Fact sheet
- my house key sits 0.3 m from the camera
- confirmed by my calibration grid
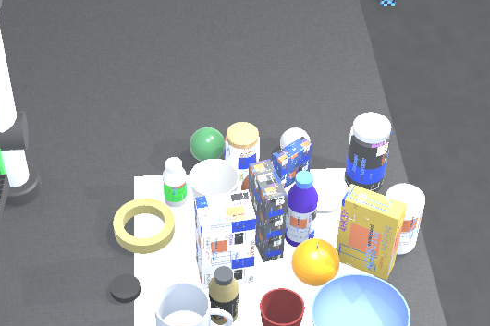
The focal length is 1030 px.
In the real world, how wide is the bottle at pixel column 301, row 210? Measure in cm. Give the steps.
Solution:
Depth ≈ 175.7 cm
Opposite edges: (286, 208), (316, 210)
Size in pixels = √((316 − 286)² + (210 − 208)²) = 30 px
Actual size = depth × size in pixels ÷ focal length = 175.7 × 30 ÷ 1030 = 5.1 cm
